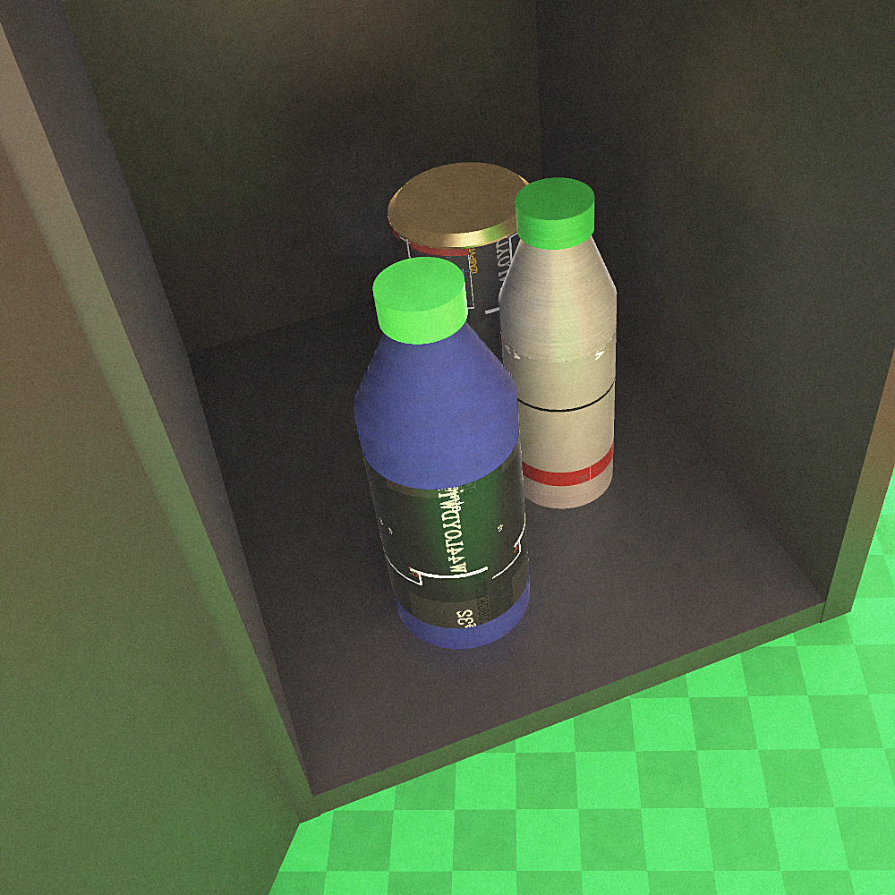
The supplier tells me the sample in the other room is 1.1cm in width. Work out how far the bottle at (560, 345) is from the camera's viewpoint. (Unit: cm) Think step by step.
Actual size: about 4.7 cm
Opposite edges: (501, 342), (615, 342)
Size in pixels = 615 - 501 = 114 px
Focal length: about 1030 px
Distance from the camera = focal length * actual size / size in pixels = 1030 * 4.7 / 114 = 42.5 cm
